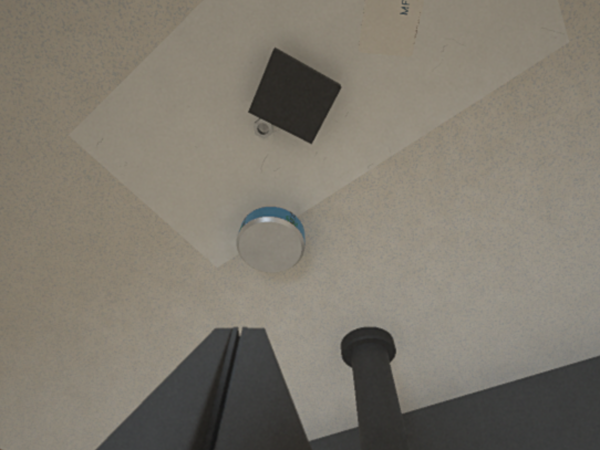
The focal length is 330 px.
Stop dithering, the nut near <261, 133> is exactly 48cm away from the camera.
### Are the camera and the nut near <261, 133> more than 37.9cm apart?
yes

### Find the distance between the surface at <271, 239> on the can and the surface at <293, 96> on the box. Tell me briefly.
Straight line: 21.5cm.

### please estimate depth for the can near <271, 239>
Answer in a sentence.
It's 52.9cm away.

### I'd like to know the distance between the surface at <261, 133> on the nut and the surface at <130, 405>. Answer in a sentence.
I get 80.1cm.

